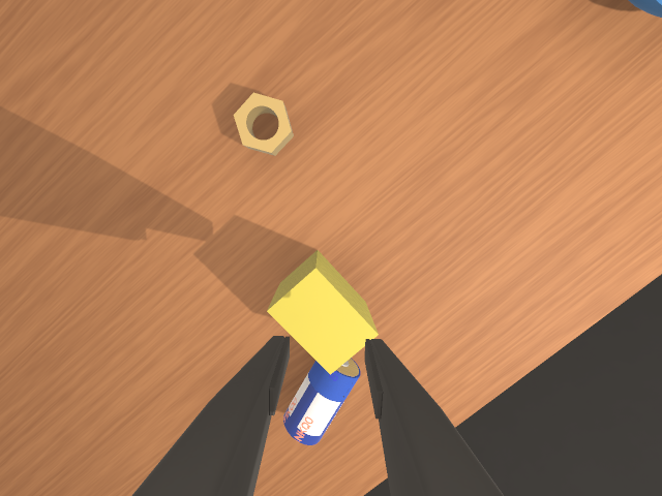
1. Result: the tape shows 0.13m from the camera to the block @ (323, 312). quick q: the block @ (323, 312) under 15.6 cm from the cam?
yes
